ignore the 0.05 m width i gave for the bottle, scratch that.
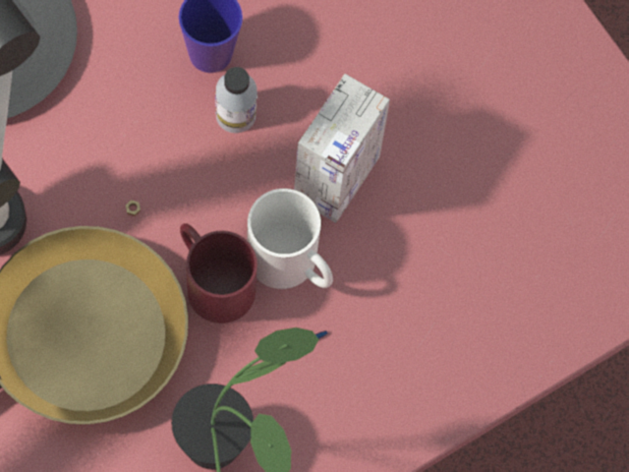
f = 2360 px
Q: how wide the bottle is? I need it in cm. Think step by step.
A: Distance from the camera ≈ 278.5 cm
Endpoints: (216, 99), (256, 99)
Span in pixels = 256 − 216 = 40 px
Physical span = distance from the camera × span in pixels / focal length = 278.5 × 40 / 2360 = 4.7 cm
